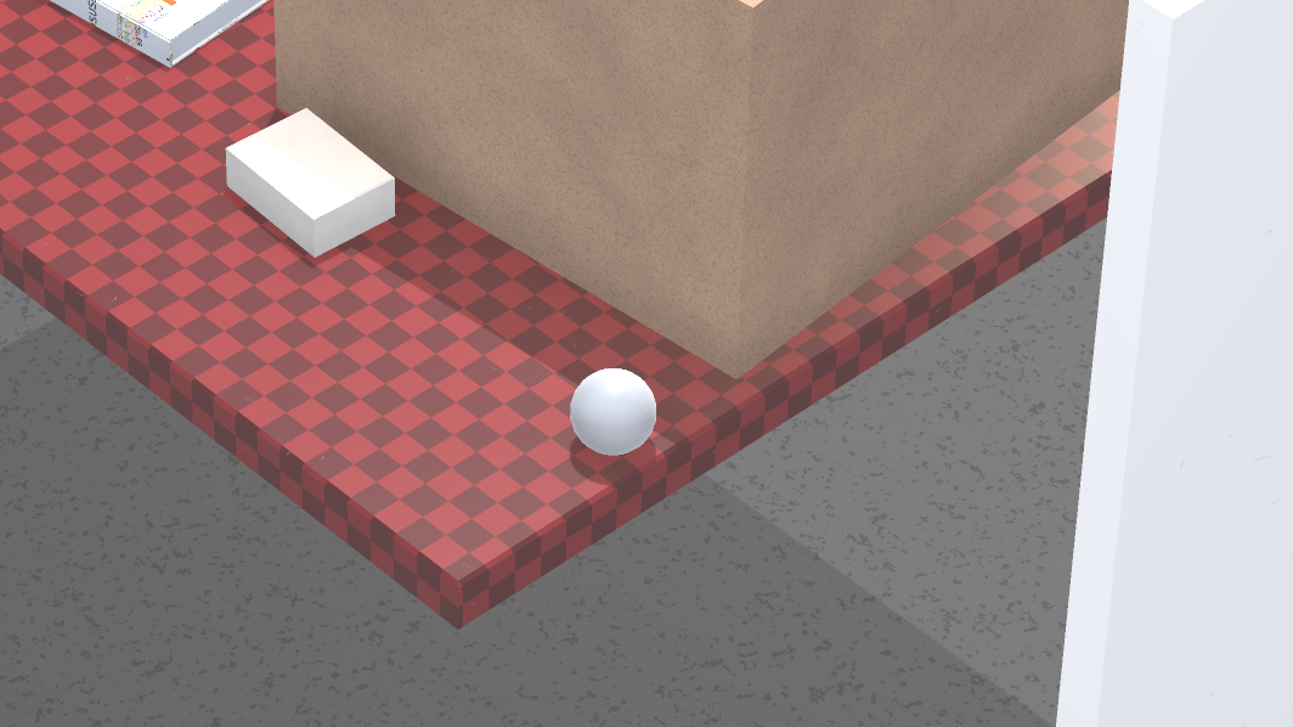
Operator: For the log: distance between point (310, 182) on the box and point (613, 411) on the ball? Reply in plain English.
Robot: 0.22 m or so.
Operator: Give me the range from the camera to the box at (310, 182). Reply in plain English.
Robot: 2.57 m, roughly.
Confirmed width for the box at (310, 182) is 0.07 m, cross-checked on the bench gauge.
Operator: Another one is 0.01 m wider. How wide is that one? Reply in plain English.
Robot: It works out to 0.08 m.
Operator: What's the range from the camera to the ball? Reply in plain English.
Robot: Depth: 2.26 m.
